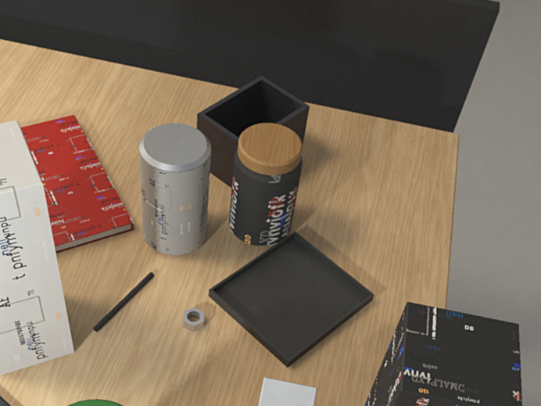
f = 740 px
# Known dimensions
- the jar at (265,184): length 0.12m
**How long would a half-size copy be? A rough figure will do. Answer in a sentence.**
Going by the figure you gave, it's 0.06m.

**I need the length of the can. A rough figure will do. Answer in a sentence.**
The span of the can along its longest direction is 0.13m.

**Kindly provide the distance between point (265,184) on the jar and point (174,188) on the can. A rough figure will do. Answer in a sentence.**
Going straight from point (265,184) on the jar to point (174,188) on the can covers 0.08m.

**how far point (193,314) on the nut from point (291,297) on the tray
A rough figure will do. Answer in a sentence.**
Point (193,314) on the nut and point (291,297) on the tray are 0.1m apart.

